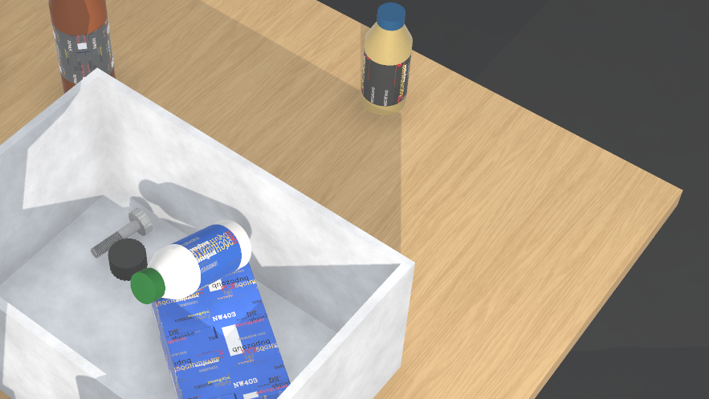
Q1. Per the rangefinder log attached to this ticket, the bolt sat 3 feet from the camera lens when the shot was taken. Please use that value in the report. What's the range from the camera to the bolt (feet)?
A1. 3 feet

